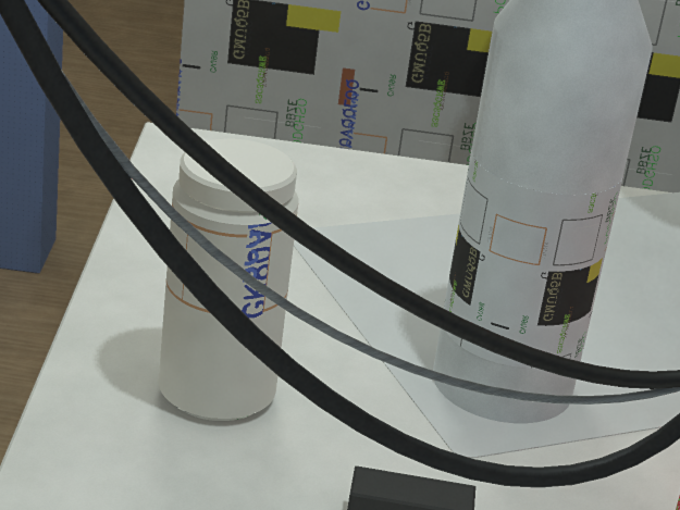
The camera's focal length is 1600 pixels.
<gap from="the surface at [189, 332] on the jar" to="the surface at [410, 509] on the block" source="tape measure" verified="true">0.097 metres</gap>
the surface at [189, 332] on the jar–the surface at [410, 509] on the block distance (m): 0.097
